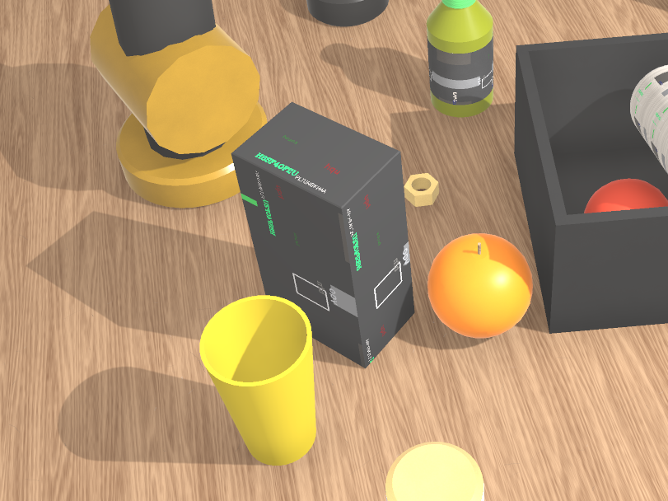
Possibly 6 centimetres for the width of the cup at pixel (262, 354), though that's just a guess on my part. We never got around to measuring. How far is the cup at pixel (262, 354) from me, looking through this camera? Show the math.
Actual size ≈ 6.3 cm
Edge pixels: (223, 401), (312, 357)
Size in pixels = √((312 - 223)² + (401 - 357)²) = 99 px
Focal length ≈ 1050 px
Depth = focal length × actual size / size in pixels = 1050 × 6.3 / 99 = 66.8 cm
